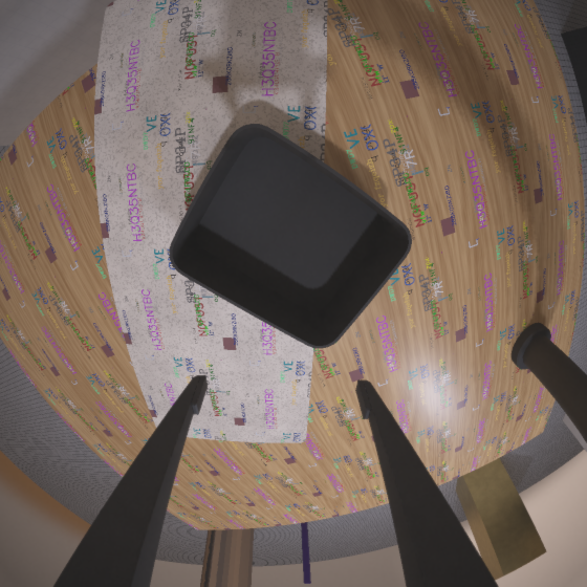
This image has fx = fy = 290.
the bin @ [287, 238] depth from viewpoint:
12.5 inches.
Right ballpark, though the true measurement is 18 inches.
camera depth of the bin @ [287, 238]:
18 inches.
